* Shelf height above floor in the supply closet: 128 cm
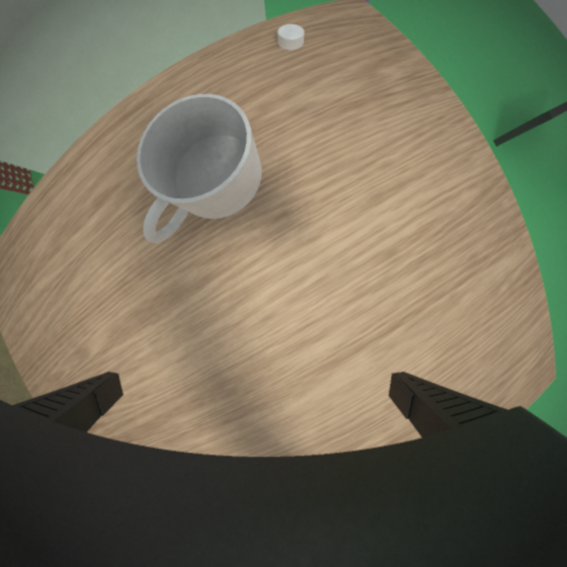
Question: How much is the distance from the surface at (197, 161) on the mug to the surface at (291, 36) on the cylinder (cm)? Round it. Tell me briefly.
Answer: roughly 18 cm

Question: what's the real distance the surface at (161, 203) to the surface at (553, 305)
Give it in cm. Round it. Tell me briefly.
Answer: Roughly 209 cm.

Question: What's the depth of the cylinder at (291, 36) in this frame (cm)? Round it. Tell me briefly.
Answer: 20 cm, roughly.

